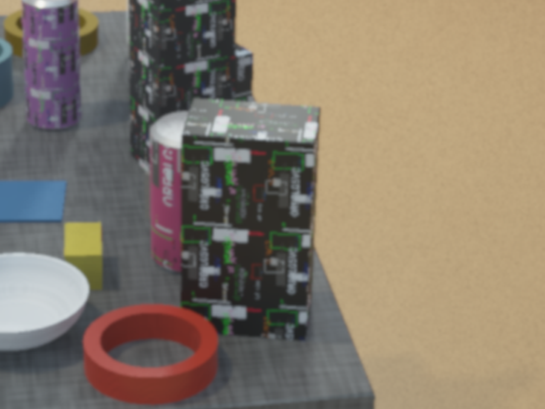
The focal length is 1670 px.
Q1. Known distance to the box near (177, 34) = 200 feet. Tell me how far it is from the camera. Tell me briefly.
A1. It looks closer to 4.8 feet, so I'd double-check that 200 feet.

